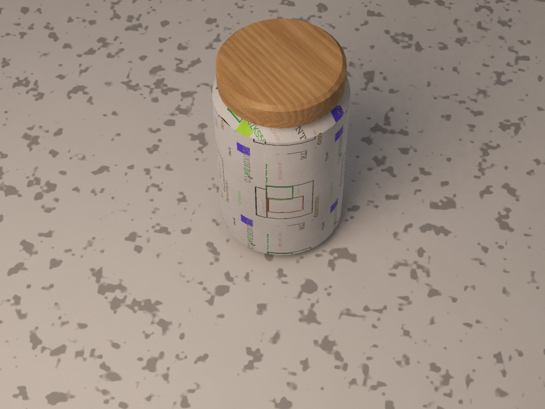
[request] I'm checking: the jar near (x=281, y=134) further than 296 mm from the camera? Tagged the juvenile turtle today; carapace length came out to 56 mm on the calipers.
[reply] yes
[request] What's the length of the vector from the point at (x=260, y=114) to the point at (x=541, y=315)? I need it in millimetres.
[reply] roughly 186 mm
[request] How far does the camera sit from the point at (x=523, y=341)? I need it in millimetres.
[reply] roughly 504 mm
